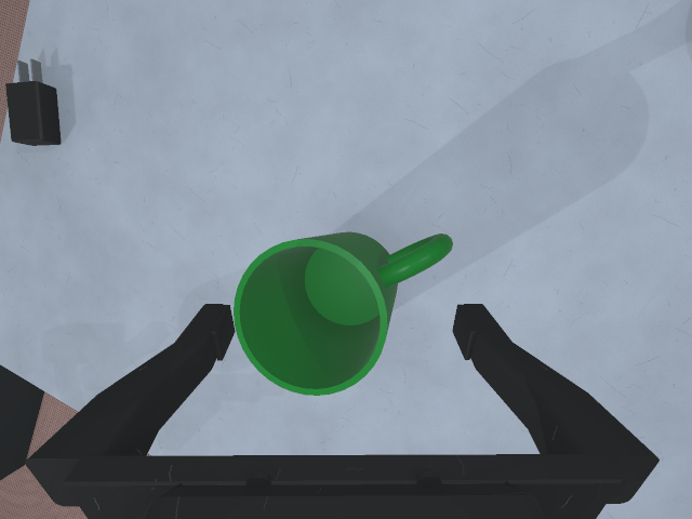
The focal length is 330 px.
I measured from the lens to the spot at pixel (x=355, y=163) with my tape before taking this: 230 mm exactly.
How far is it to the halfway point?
115 mm

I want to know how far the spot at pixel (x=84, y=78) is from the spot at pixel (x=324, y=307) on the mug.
264 mm

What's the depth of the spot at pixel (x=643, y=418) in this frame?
212 mm

